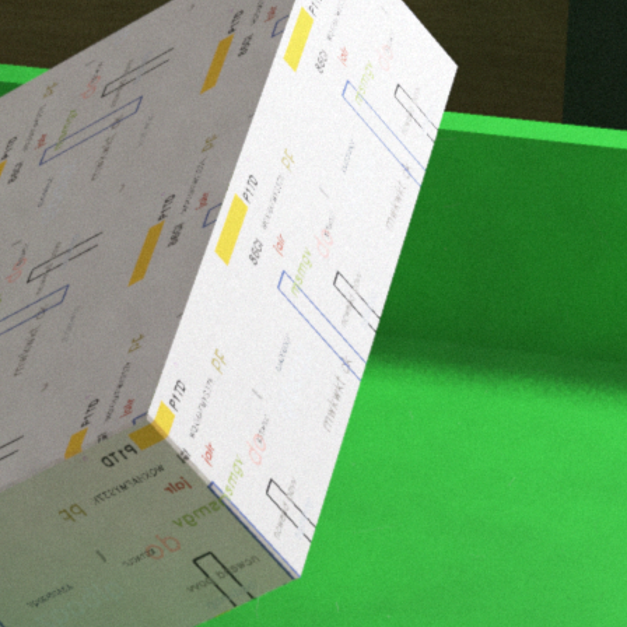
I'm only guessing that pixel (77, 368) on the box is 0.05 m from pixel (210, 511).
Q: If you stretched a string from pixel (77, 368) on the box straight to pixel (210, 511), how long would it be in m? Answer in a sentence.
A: Taking depth into account, pixel (77, 368) on the box and pixel (210, 511) are 0.06 m apart.
